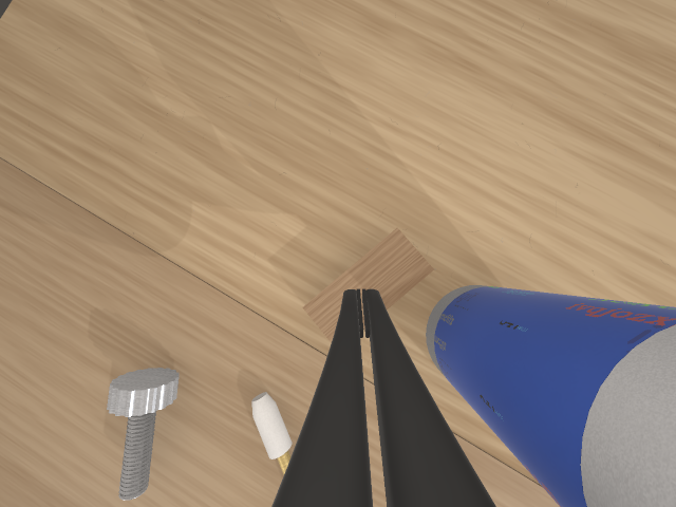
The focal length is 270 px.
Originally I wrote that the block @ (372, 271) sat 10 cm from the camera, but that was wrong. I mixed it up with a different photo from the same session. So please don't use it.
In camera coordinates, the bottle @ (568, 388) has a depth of 5 cm.
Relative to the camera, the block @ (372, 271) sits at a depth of 13 cm.
